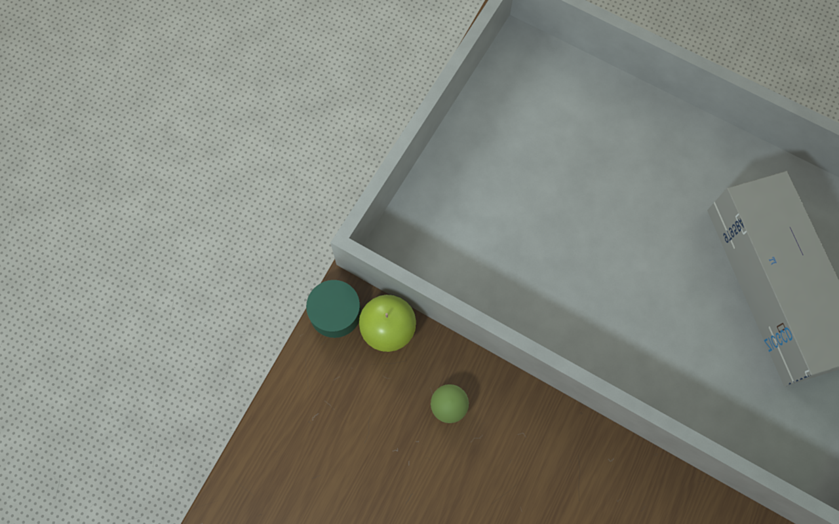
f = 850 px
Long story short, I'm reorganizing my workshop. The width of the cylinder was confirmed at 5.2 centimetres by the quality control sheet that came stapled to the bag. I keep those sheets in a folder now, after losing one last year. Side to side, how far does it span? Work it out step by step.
Actual span = 5.2 cm (given)
No estimate is needed, so the answer is 5.2 cm.
